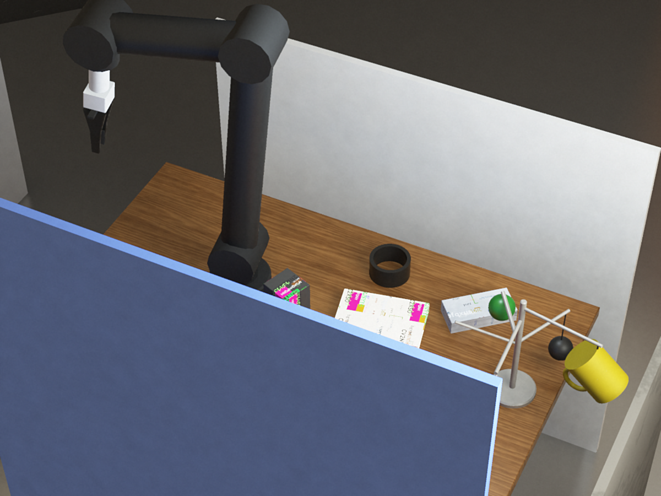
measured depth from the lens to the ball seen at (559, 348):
2.94 metres
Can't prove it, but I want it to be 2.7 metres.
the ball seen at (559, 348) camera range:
2.94 metres
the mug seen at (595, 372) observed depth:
2.7 metres
